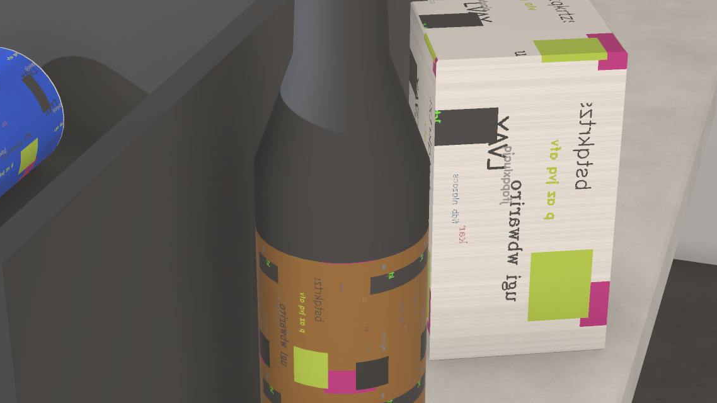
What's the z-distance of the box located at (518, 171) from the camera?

It's about 66.7 cm away.

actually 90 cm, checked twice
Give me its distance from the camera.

That's 90 cm.

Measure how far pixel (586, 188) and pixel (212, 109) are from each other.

Straight line: 25.2 cm.

